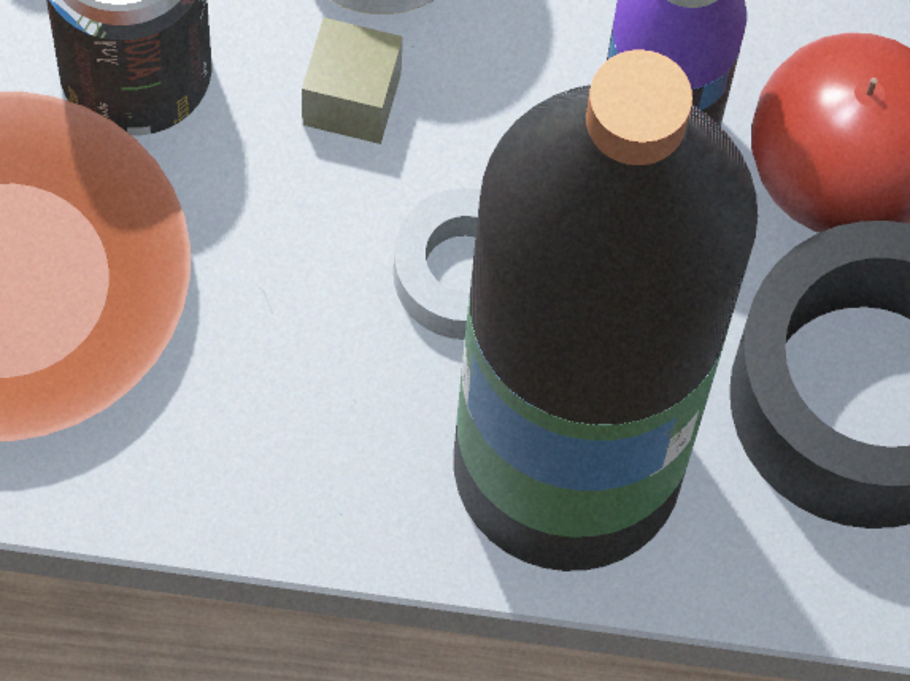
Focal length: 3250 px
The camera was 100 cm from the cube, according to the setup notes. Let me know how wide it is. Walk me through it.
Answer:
Distance = 100.0 cm (from the question)
Edges: (308, 69), (394, 91)
Size in pixels = sqrt((394 - 308)^2 + (91 - 69)^2) = 89 px
True size = distance * size in pixels / focal length = 100.0 * 89 / 3250 = 2.7 cm
